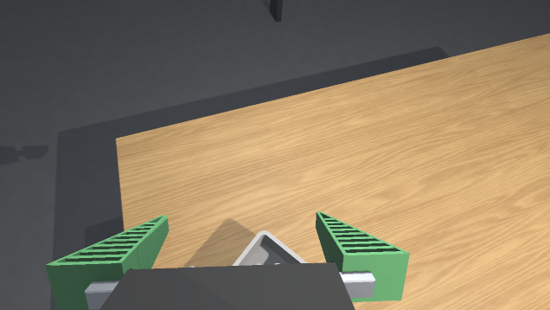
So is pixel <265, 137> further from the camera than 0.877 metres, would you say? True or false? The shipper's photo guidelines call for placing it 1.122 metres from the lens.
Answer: false
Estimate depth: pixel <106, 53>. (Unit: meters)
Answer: 1.561
